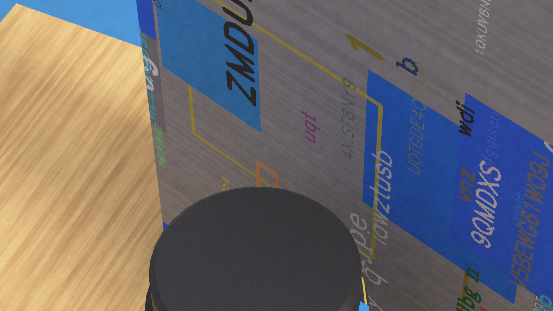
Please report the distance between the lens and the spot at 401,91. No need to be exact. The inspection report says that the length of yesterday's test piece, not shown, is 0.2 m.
Looks like 0.43 m.

